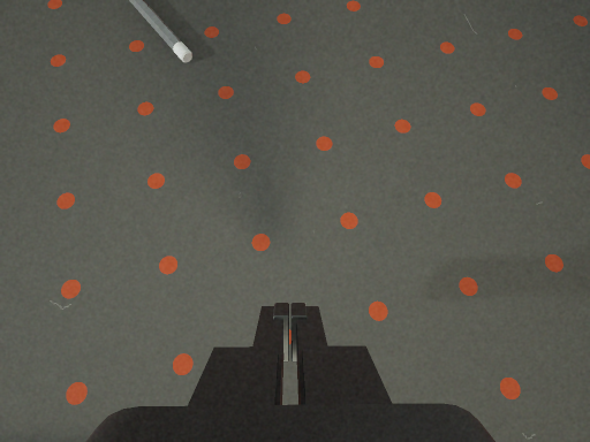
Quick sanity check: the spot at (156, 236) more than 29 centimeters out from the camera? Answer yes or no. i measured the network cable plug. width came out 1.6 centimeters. no
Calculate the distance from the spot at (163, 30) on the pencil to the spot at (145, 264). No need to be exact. Approximately 17 centimeters.
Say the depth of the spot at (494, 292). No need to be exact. Depth: 20 centimeters.
